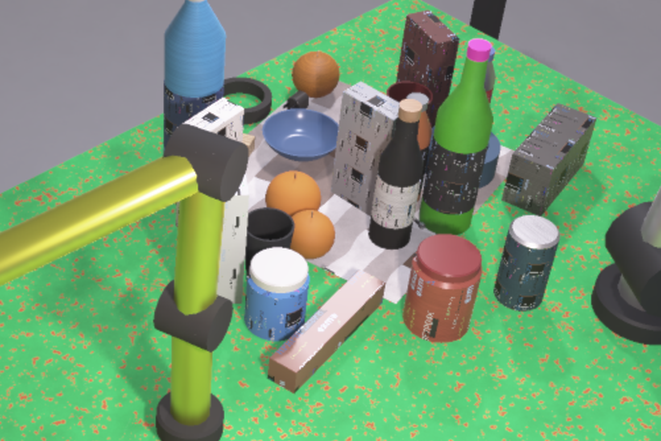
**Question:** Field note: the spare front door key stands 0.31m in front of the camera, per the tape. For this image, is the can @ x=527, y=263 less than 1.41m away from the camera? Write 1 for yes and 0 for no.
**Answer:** 0

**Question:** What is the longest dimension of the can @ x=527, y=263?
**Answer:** 0.13m.

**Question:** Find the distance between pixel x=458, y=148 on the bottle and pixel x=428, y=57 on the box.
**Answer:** 0.25m.

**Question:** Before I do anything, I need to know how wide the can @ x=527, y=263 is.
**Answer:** 0.06m.

